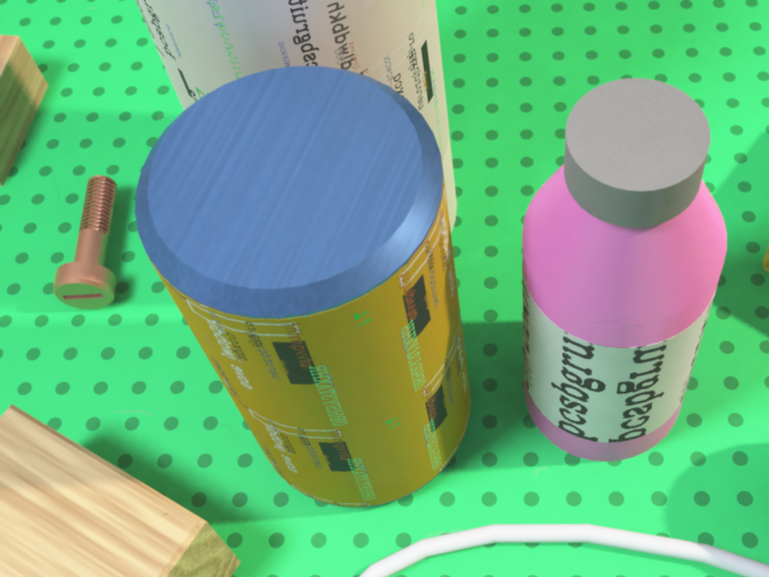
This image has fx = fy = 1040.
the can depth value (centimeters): 21
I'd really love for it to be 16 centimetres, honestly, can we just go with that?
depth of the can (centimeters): 21
